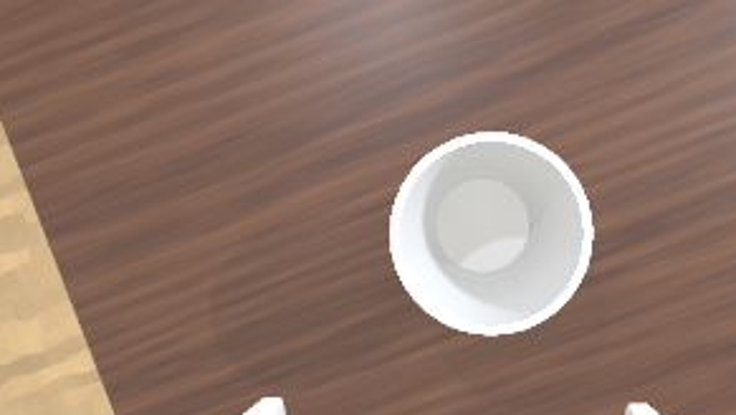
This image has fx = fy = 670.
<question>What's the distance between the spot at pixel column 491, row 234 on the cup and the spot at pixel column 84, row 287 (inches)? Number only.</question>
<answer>7.5</answer>
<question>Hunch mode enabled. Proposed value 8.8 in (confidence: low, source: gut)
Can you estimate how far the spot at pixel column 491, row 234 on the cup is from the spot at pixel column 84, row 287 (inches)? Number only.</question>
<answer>7.5</answer>
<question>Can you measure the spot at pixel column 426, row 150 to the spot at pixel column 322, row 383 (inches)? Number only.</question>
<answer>4.6</answer>
